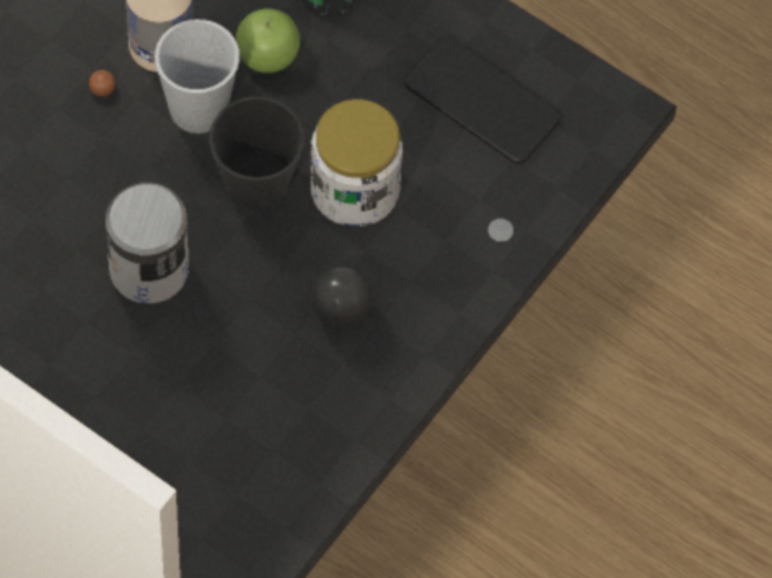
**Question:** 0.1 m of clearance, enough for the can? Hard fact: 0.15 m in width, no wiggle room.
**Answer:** No

